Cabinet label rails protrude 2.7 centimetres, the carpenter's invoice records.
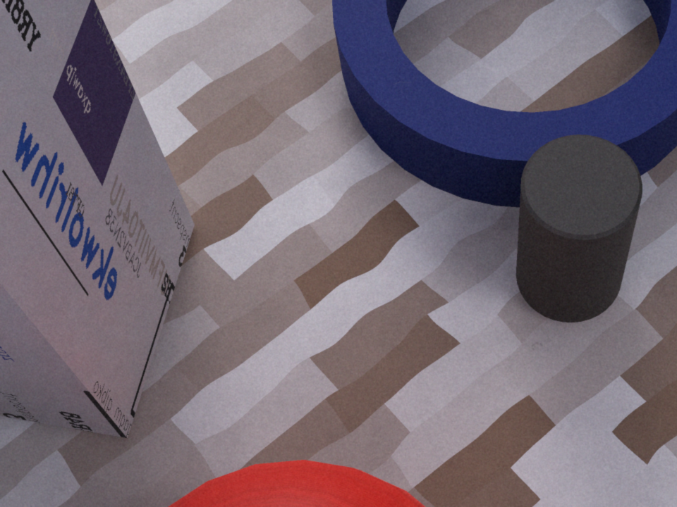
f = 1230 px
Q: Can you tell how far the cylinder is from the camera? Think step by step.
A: Physical size ≈ 2.6 cm
Edges: (518, 225), (632, 231)
Apparent size = √((632 - 518)² + (231 - 225)²) = 114 px
Distance = focal length · physical size / apparent size = 1230 · 2.6 / 114 = 28.1 cm
